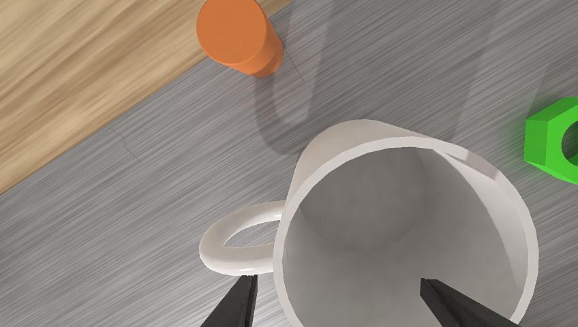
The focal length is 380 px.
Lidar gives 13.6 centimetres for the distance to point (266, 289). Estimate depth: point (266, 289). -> 13.6 centimetres, going by the figure you gave.
